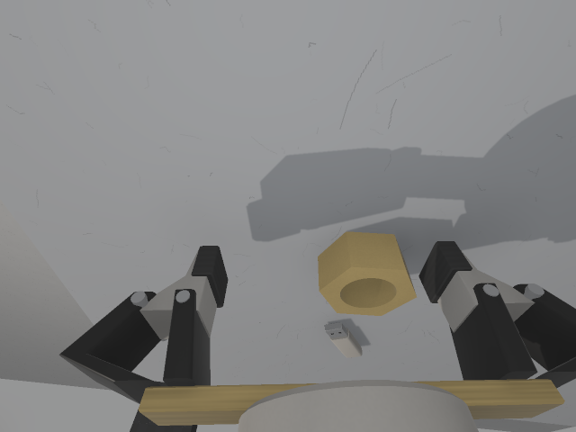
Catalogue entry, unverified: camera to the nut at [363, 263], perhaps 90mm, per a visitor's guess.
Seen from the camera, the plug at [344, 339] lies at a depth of 185mm.
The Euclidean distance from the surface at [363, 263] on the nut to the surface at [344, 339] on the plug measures 99mm.
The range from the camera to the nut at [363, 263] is 111mm.
